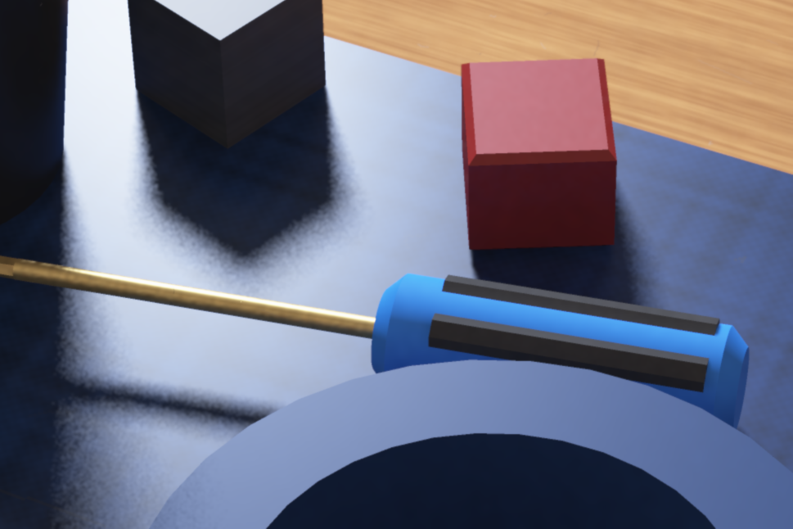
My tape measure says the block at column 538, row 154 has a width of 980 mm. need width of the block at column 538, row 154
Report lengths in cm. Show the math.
980 mm can't be right, so I'll go by the picture.
Depth ~ 54.7 cm
Edge pixels: (463, 156), (615, 151)
Apparent size = sqrt((615 - 463)**2 + (156 - 151)**2) = 152 px
Focal length ~ 3230 px
True size = depth * apparent size / focal length = 54.7 * 152 / 3230 = 2.6 cm
